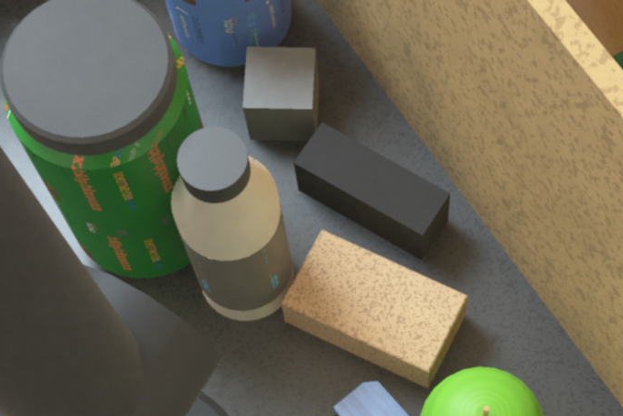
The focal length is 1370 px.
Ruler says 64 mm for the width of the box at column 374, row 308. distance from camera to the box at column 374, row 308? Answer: 879 mm from the camera.
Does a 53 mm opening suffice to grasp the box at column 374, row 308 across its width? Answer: No
